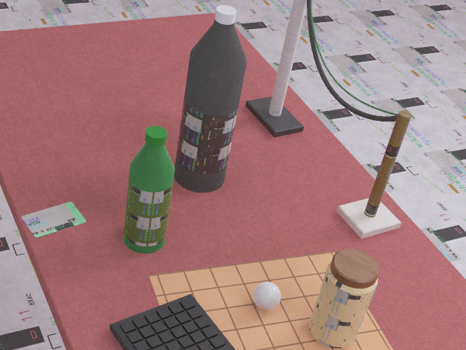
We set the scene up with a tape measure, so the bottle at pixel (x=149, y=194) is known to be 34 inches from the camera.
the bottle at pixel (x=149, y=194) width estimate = 2 inches
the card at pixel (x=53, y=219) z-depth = 37 inches
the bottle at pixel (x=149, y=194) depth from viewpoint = 34 inches
